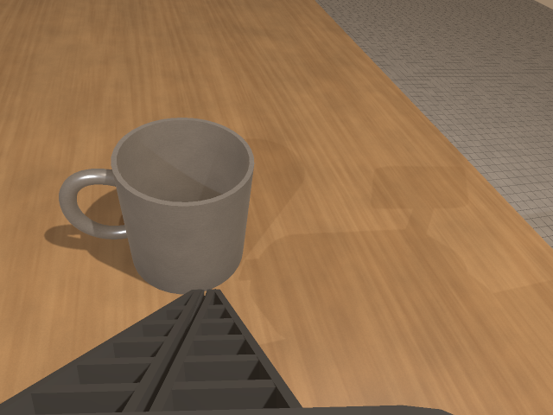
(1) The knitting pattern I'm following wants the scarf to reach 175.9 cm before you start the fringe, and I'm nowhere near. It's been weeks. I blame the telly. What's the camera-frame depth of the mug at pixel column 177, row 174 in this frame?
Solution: about 28.5 cm
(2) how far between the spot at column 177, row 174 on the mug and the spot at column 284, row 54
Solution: about 35.5 cm
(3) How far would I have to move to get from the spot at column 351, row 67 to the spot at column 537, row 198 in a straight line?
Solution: about 156.6 cm
